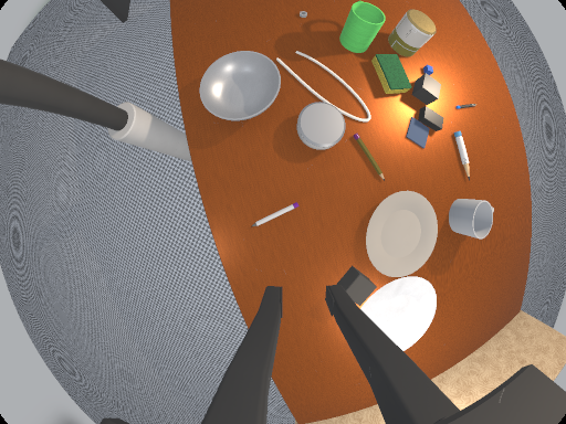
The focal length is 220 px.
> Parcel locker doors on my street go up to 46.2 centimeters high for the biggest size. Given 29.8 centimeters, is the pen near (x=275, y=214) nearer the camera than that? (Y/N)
N
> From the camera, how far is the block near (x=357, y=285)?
36.1 centimeters
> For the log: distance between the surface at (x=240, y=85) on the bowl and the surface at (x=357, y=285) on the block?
43.8 centimeters
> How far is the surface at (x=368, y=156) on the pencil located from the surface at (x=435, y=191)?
18.4 centimeters
